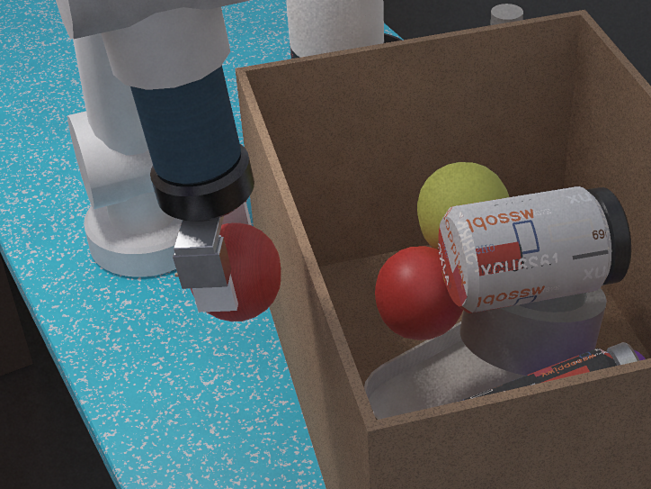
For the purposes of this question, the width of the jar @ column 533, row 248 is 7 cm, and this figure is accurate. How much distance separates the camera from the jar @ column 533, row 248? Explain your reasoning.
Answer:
Physical size ≈ 7.0 cm, as given
Opposite edges: (526, 194), (543, 299)
Size in the image = sqrt((543 - 526)^2 + (299 - 194)^2) = 106 px
Focal length ≈ 1190 px
Distance = focal length * physical size / size in the image = 1190 * 7.0 / 106 = 78.6 cm
